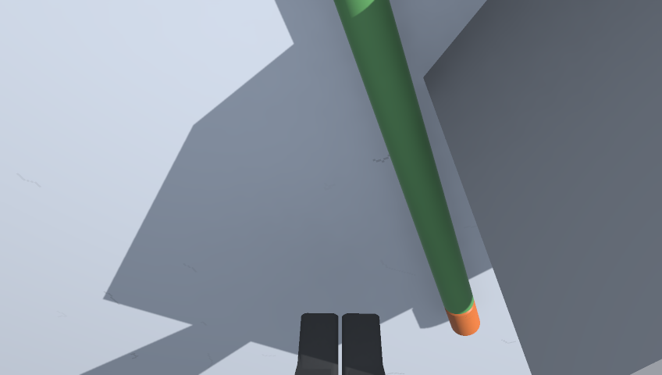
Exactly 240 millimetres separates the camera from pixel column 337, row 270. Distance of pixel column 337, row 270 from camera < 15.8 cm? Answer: No
